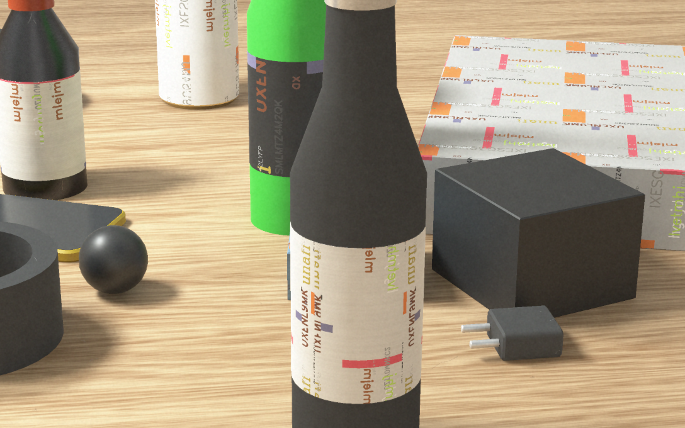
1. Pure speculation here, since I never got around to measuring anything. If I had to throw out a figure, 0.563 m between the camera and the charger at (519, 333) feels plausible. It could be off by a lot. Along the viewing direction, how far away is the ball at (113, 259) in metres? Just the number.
0.812
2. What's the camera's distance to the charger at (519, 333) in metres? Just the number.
0.754
